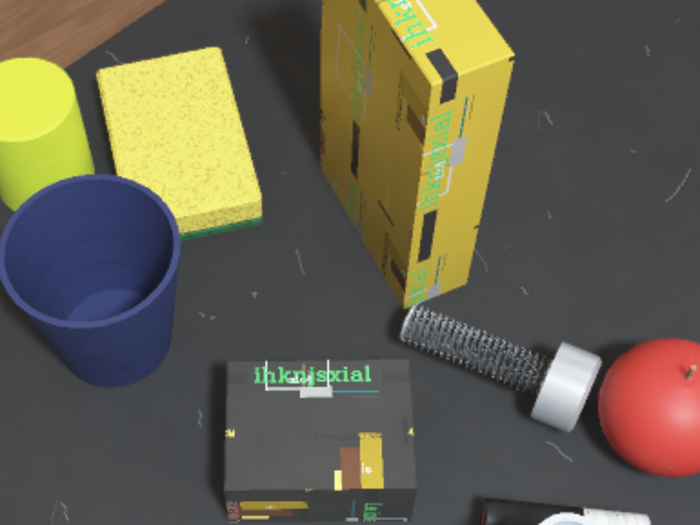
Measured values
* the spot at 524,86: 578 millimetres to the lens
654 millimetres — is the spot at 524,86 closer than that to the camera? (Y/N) Y
